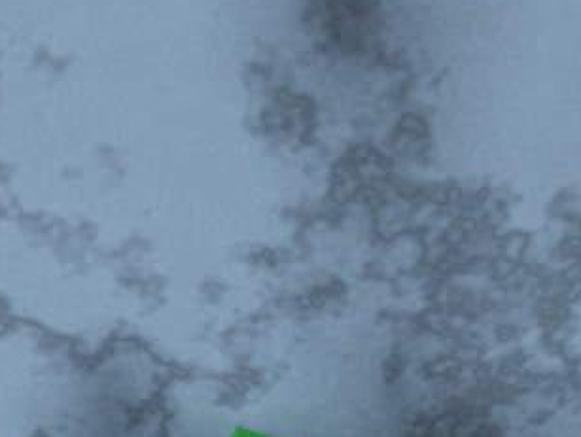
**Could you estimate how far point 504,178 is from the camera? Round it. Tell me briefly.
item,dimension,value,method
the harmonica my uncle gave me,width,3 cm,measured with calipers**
Somewhere near 25 cm.

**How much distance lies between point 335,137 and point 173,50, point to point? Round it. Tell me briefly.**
~4 cm

